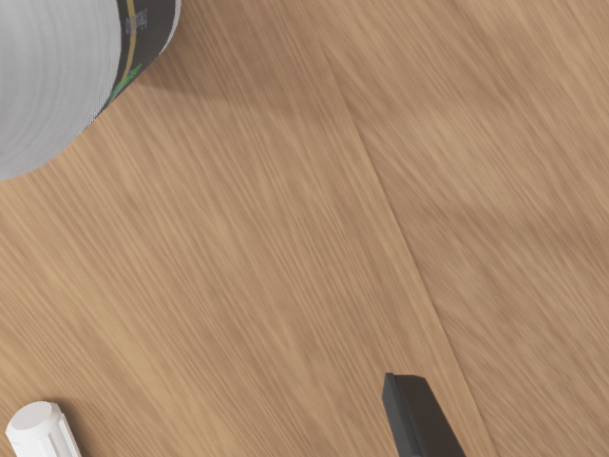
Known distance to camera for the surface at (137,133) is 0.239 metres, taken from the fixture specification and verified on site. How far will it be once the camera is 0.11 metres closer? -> 0.129 metres
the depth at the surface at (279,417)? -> 0.309 metres
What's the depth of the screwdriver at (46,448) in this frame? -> 0.276 metres
